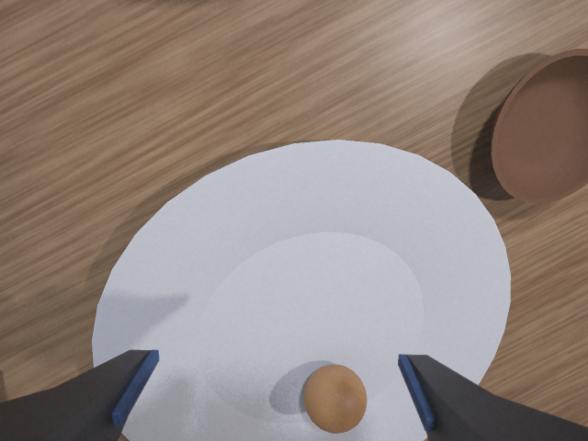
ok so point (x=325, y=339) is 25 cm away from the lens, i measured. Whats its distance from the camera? 25 cm
